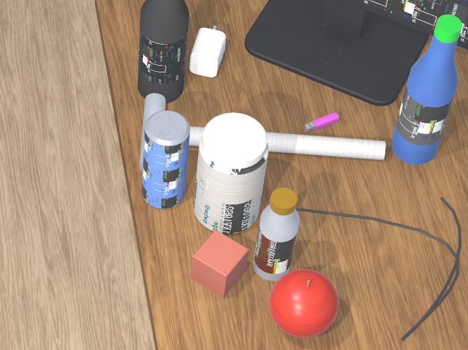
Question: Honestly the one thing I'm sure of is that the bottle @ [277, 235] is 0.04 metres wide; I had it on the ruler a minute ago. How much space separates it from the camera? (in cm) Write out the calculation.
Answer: Actual span = 4.0 cm, as given
Opposite edges: (258, 230), (296, 237)
Apparent span = √((296 − 258)² + (237 − 230)²) = 39 px
Focal length ≈ 1480 px
Distance = focal length × actual span / apparent span = 1480 × 4.0 / 39 = 151.8 cm
